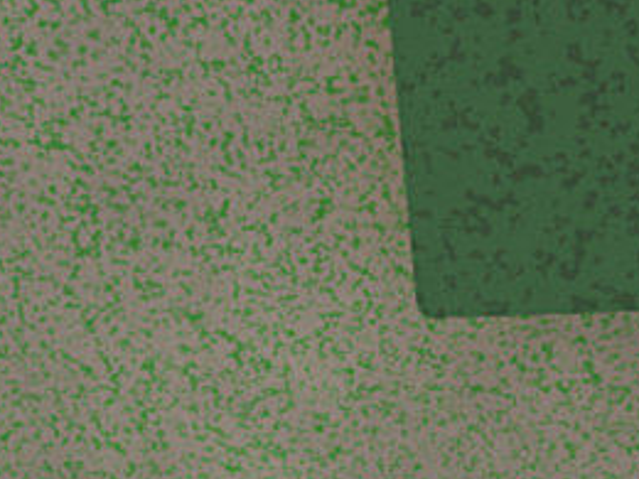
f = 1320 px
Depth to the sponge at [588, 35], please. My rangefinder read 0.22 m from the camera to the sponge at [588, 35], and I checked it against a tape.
That's given as 0.22 m.
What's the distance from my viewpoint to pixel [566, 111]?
It's 0.227 m away.
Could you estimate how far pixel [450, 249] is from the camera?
That's 0.243 m.
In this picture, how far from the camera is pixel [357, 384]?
Depth: 0.29 m.
